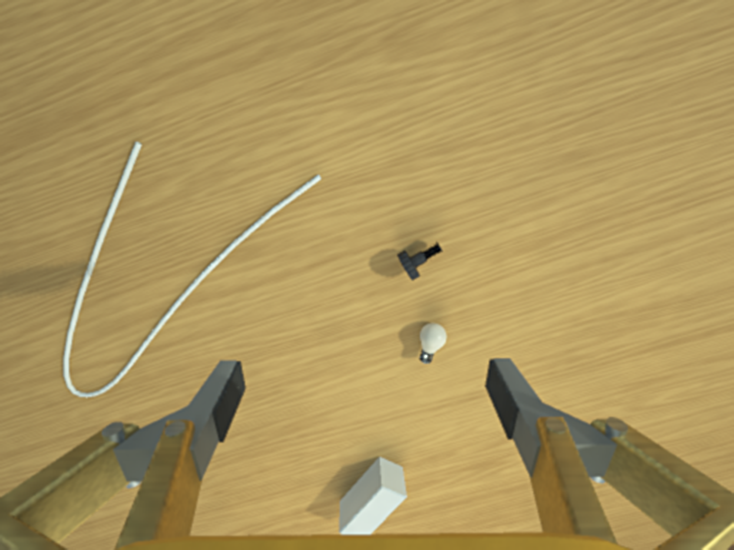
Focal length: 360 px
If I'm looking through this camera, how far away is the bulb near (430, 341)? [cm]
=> 35.9 cm
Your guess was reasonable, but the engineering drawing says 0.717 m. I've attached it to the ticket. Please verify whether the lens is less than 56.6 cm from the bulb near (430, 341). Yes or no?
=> No
